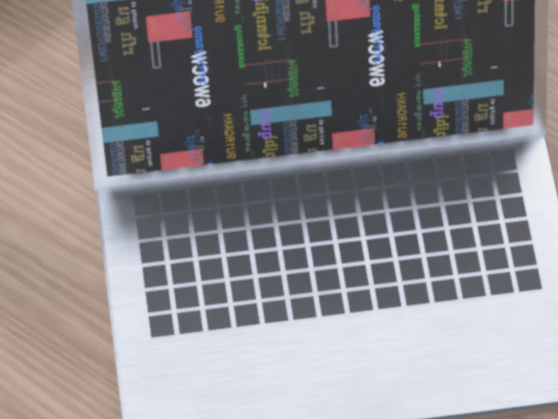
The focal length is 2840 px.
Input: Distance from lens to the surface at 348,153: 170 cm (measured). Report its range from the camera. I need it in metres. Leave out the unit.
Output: 1.7
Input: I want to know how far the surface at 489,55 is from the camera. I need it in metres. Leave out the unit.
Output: 1.66
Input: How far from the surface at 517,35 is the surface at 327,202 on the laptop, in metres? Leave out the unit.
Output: 0.15
